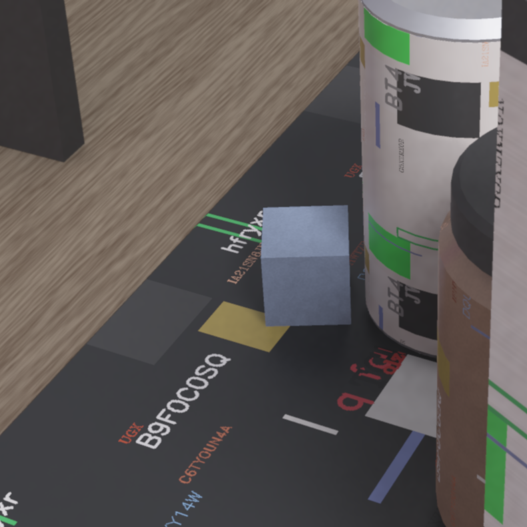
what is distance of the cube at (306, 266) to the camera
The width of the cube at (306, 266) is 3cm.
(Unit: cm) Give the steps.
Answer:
Physical span ~ 3.0 cm, as given
Edge pixels: (262, 267), (349, 264)
Span in pixels = sqrt((349 - 262)**2 + (267 - 264)**2) = 87 px
Focal length ~ 1650 px
Distance = focal length * physical span / span in pixels = 1650 * 3.0 / 87 = 56.9 cm
